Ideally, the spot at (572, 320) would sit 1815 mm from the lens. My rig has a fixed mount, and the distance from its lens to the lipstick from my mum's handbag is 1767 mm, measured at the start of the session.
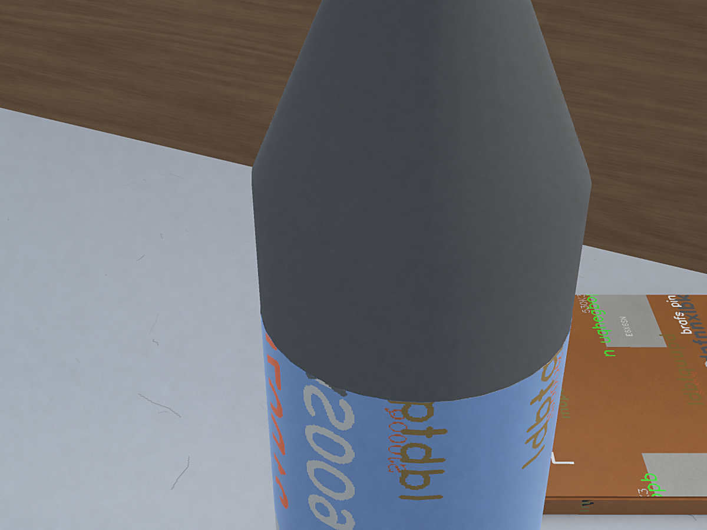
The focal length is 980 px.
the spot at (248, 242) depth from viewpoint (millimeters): 541
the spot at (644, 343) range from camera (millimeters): 451
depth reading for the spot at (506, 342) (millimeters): 206
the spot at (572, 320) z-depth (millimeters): 466
